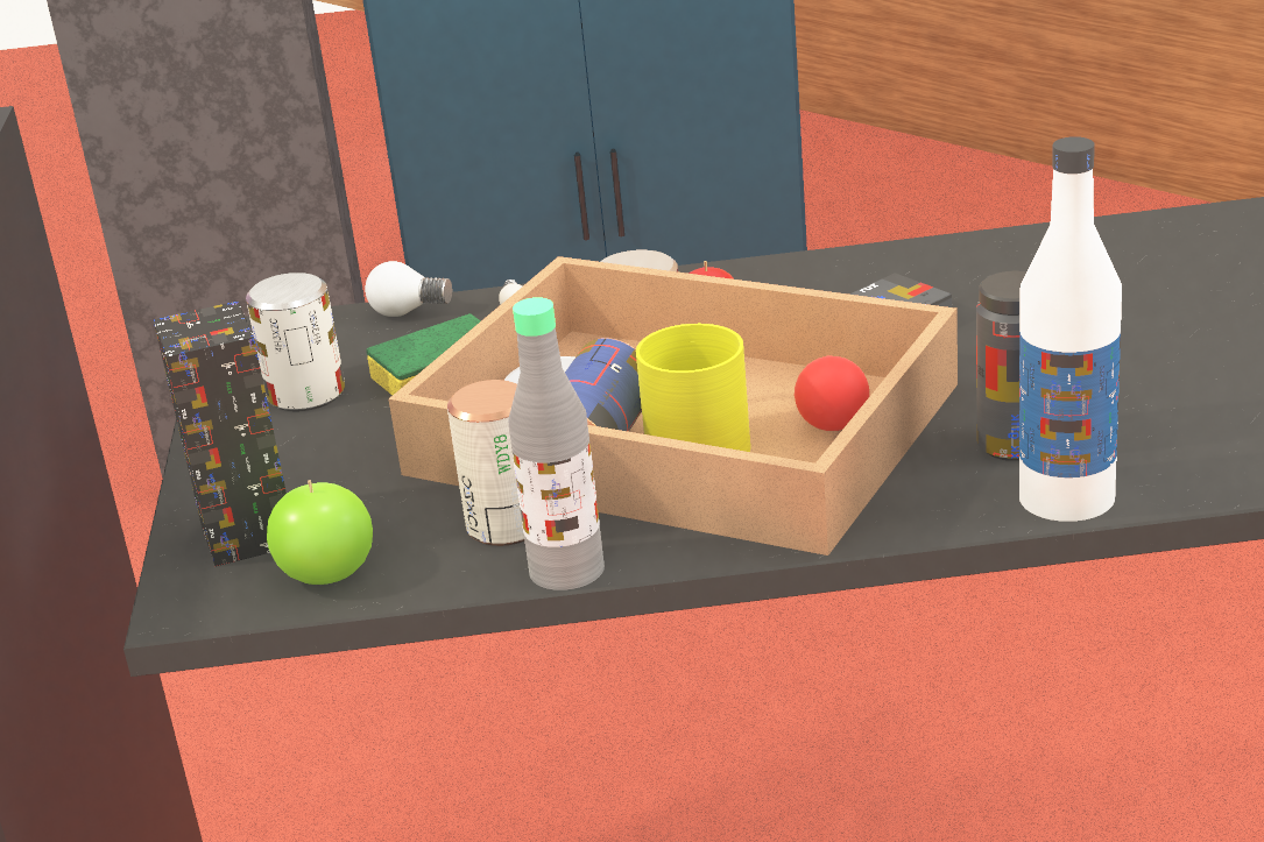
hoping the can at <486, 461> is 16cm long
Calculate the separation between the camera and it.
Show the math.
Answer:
Actual size ≈ 13.2 cm
Opposite edges: (481, 381), (489, 544)
Apparent size = √((489 - 481)² + (544 - 381)²) = 163 px
Focal length ≈ 2090 px
Depth = focal length · actual size / apparent size = 2090 · 13.2 / 163 = 169.3 cm
